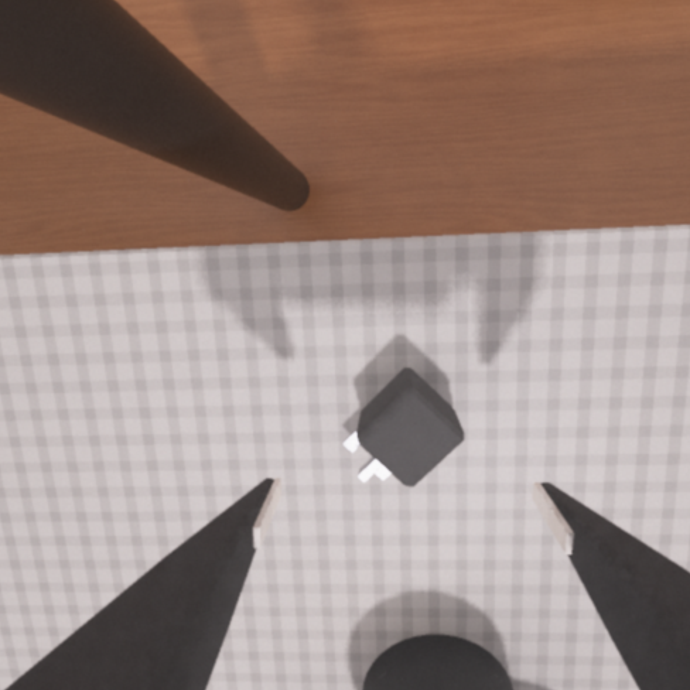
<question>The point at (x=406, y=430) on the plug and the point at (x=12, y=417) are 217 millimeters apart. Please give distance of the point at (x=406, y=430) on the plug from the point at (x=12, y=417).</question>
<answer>It comes to 217 millimeters.</answer>
